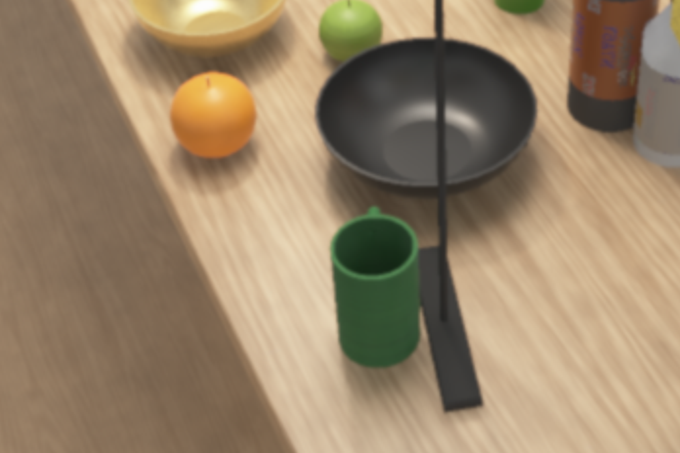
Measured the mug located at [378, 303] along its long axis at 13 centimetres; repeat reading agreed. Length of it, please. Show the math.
Physical span = 13.0 cm, as given
No estimate is needed, so the answer is 13.0 cm.
